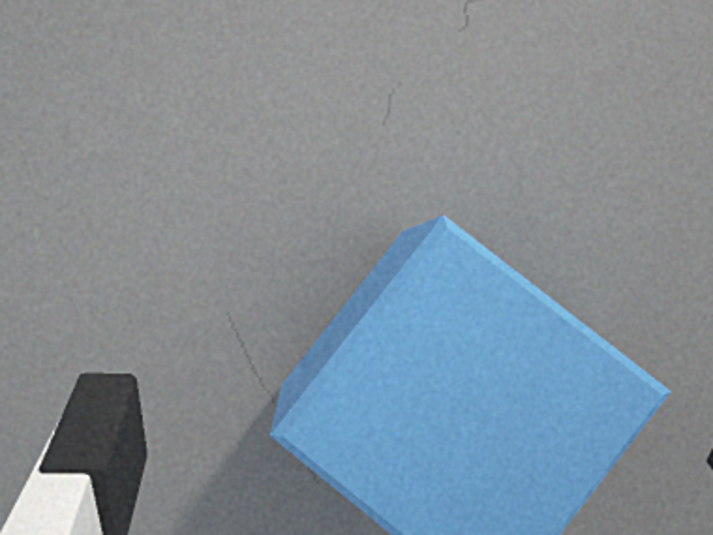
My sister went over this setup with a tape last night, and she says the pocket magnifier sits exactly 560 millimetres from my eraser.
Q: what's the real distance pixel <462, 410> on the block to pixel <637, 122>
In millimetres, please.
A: About 83 millimetres, straight-line.
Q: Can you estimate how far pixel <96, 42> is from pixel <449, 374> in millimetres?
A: roughly 104 millimetres
